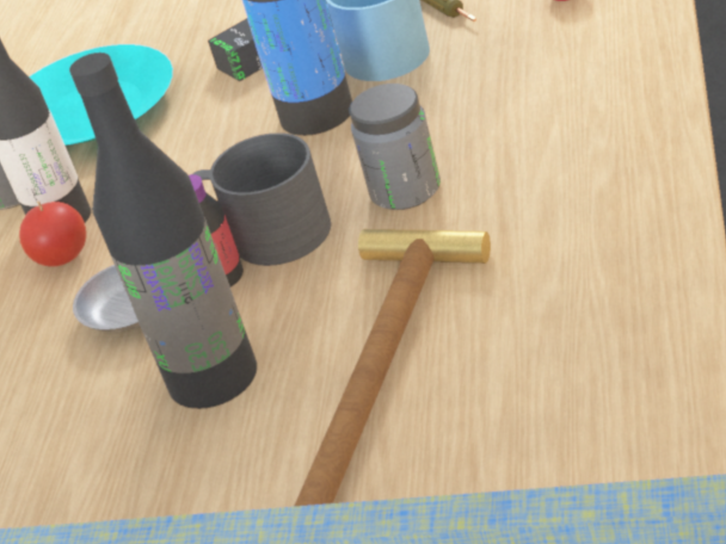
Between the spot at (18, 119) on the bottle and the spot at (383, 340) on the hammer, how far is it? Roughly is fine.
0.42 m
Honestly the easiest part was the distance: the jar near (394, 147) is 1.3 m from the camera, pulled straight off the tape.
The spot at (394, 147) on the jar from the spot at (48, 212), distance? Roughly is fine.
0.33 m
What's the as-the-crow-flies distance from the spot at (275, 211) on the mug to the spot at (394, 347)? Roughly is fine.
0.18 m
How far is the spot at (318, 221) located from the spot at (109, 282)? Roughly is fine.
0.2 m
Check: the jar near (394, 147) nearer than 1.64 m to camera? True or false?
true
